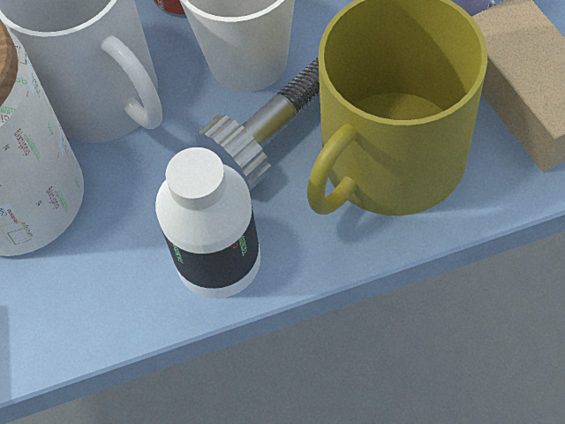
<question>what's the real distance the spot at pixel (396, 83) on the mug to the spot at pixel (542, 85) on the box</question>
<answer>That's roughly 9.1 cm.</answer>
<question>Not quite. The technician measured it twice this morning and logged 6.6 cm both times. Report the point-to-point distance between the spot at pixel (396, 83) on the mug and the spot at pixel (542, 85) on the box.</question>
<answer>6.6 cm</answer>
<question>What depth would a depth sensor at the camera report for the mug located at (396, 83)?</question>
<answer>It's 46.4 cm away.</answer>
